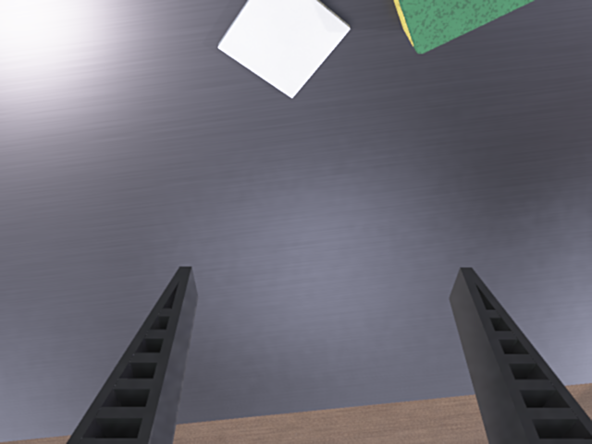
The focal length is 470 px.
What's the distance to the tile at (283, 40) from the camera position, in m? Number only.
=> 0.272
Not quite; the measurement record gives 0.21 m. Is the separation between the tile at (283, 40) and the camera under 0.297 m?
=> Yes
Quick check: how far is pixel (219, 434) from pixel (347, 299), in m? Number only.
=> 1.483
